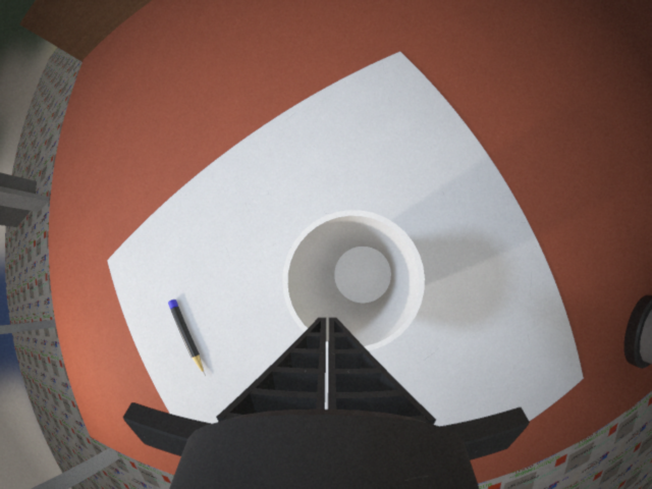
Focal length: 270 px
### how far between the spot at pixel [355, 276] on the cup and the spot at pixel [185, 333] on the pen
0.191 meters

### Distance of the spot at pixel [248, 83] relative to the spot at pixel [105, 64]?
0.481 meters

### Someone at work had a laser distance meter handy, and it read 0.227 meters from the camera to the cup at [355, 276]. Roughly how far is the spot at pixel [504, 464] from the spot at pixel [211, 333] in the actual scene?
0.364 meters

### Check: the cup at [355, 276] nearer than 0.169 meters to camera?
no

